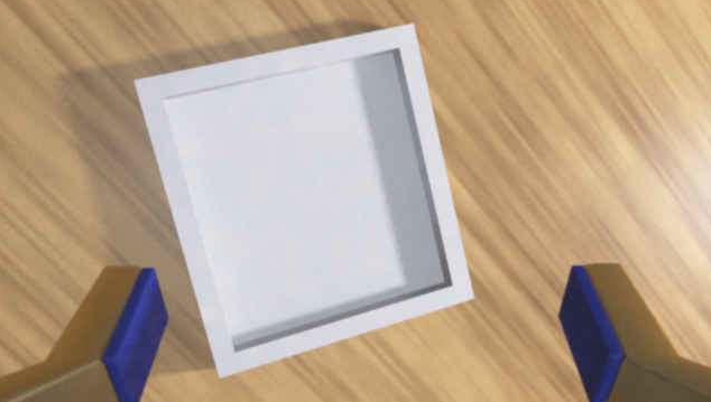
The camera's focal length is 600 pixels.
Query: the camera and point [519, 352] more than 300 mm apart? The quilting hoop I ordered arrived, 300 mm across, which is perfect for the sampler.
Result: No.
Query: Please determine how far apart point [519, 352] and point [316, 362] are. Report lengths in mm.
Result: 87 mm.
